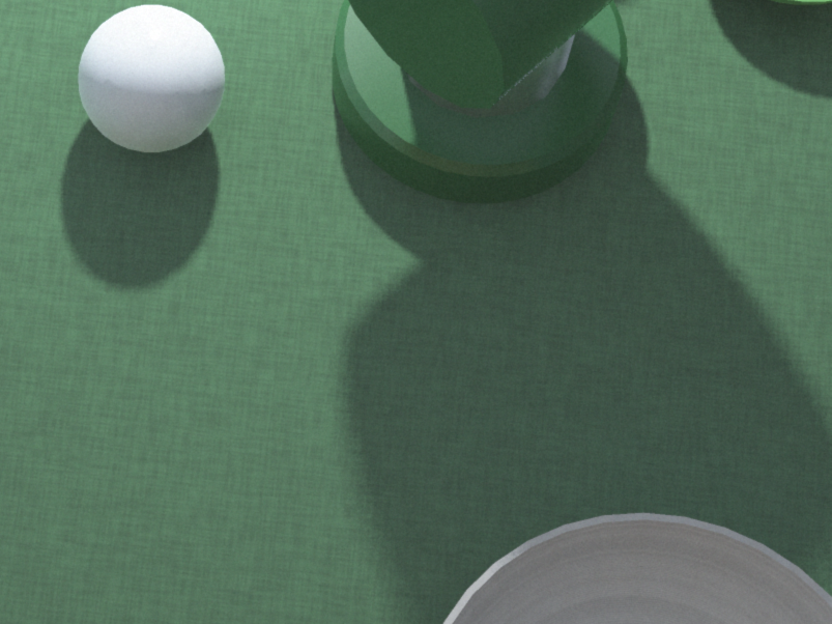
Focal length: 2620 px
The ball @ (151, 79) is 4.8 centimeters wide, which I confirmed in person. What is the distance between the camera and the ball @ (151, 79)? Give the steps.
Physical span ≈ 4.8 cm (from the question)
Edges: (79, 78), (224, 78)
Apparent span = 224 − 79 = 145 px
Distance from the camera = focal length × physical span / apparent span = 2620 × 4.8 / 145 = 86.7 cm
